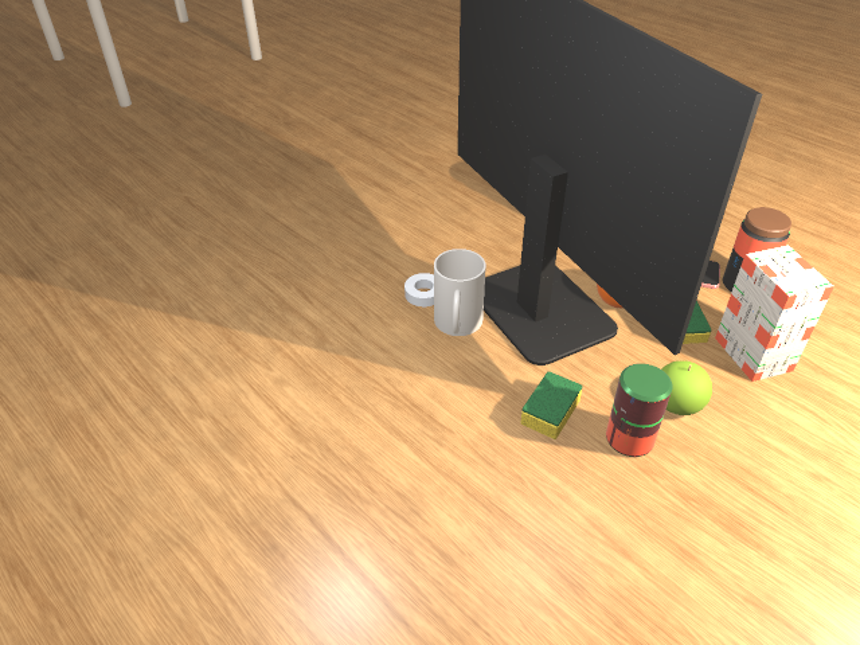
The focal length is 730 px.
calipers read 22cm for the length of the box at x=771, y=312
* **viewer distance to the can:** 107.5cm
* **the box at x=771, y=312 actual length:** 22cm
